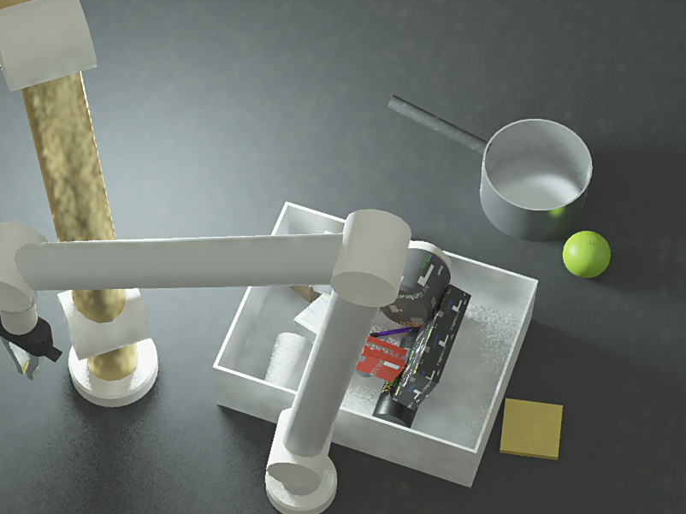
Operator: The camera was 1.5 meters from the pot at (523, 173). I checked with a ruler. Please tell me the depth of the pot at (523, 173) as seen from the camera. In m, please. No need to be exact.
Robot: 1.5 meters
